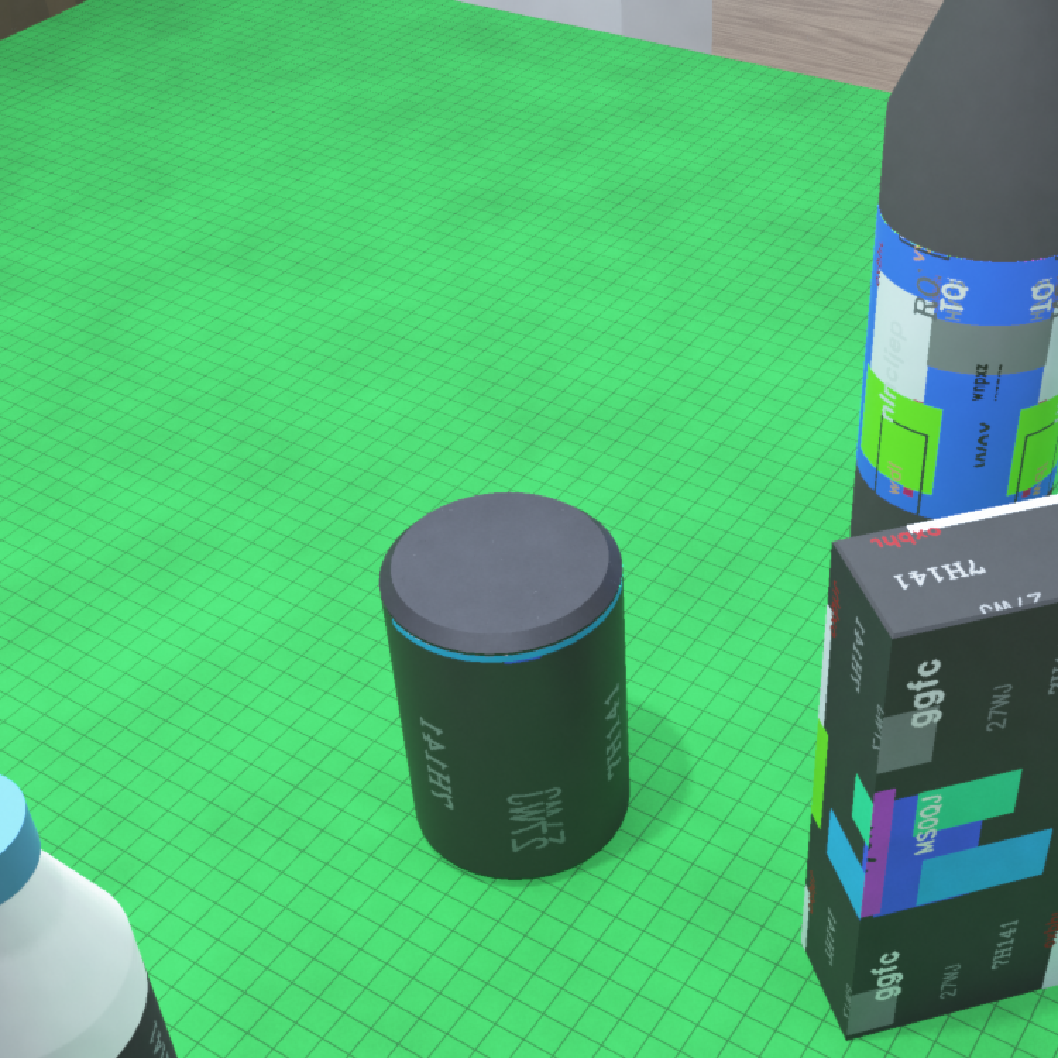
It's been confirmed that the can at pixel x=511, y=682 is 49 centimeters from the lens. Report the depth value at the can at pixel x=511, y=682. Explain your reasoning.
Depth = 49.0 cm (given)
No estimate is needed, so the answer is 49.0 cm.
